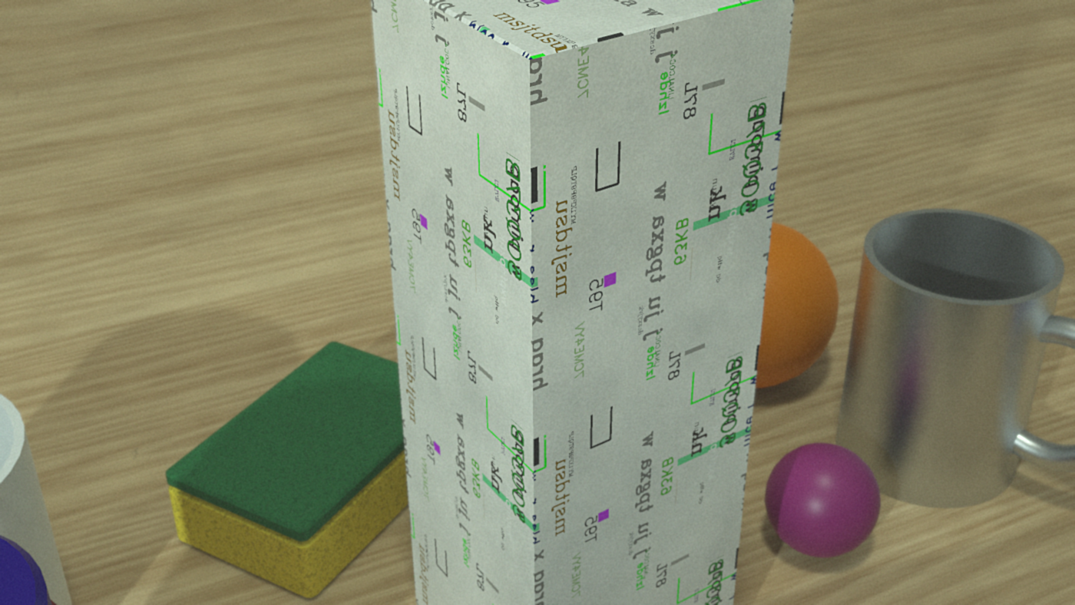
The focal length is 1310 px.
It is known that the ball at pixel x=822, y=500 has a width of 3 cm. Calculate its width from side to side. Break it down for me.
Real size = 3.0 cm (your figure)
No estimate is needed, so the answer is 3.0 cm.
